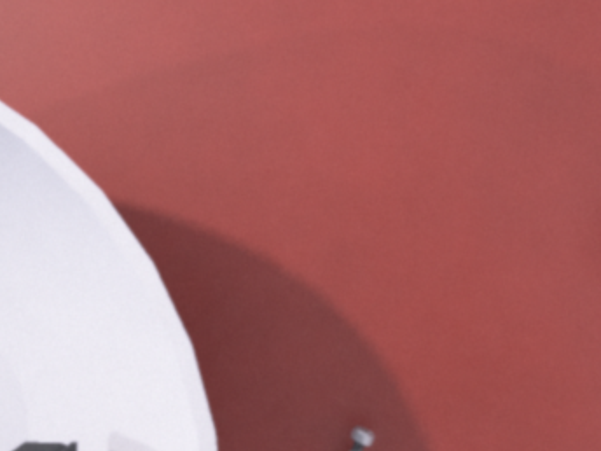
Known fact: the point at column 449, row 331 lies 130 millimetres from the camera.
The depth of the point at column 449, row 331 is 130 millimetres.
